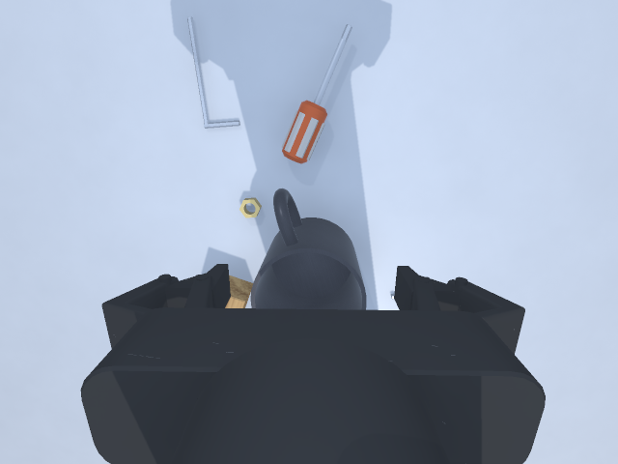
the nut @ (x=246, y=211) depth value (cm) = 28.6
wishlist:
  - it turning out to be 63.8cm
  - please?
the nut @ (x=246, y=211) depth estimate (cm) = 28.6
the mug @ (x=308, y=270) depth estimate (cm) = 30.1
